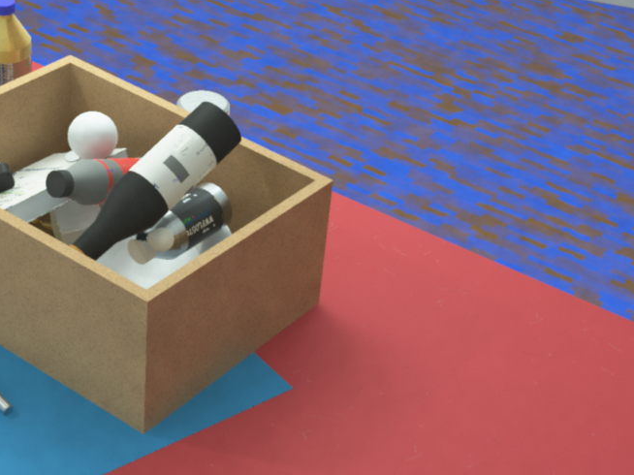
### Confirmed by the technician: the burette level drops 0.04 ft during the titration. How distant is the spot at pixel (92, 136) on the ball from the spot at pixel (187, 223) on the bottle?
Roughly 0.5 ft

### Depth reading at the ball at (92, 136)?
Roughly 5.2 ft

